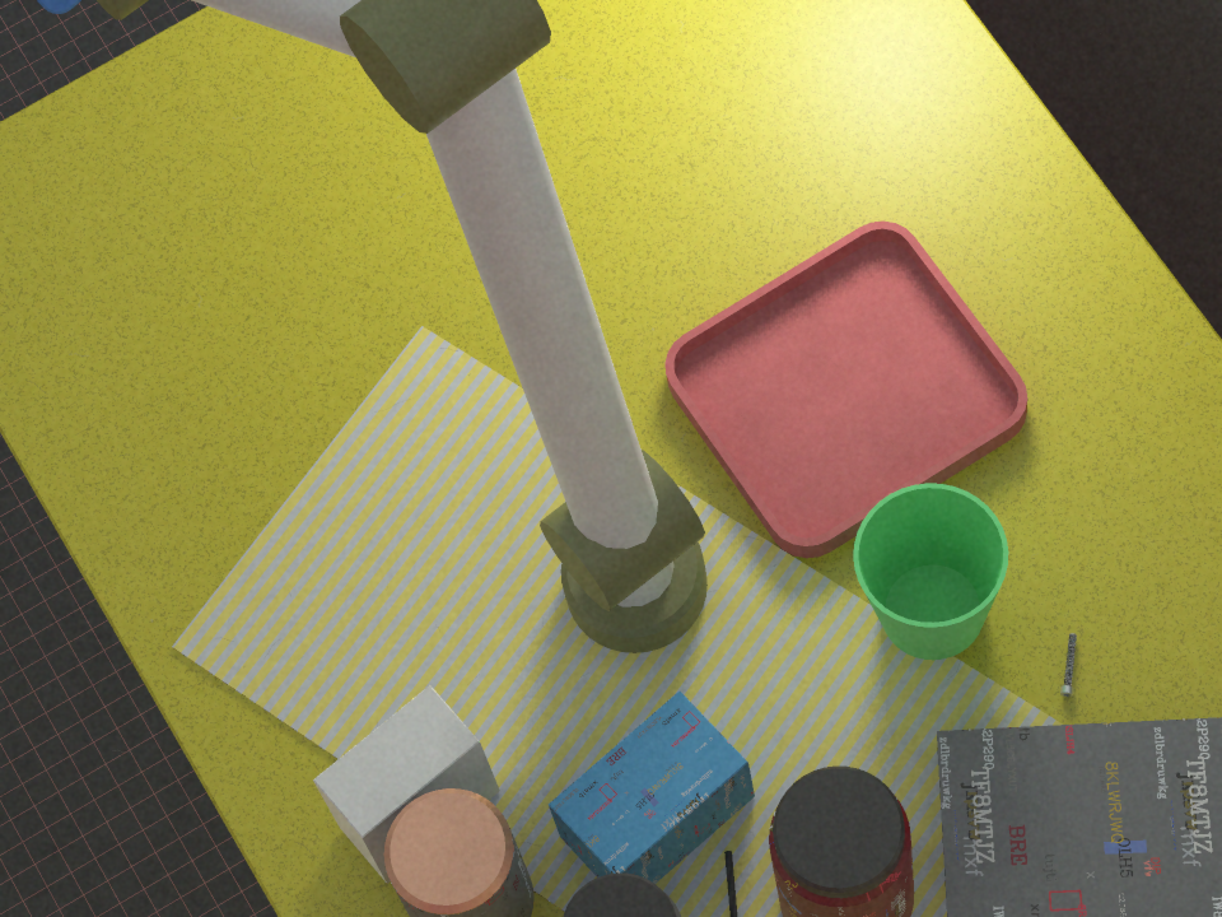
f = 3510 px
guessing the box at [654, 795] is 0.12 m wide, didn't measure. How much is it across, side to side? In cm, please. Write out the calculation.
Distance ≈ 204.1 cm
Endpoints: (582, 860), (723, 737)
Apparent size = sqrt((723 - 582)^2 + (860 - 737)^2) = 187 px
Real size = distance * apparent size / focal length = 204.1 * 187 / 3510 = 10.9 cm
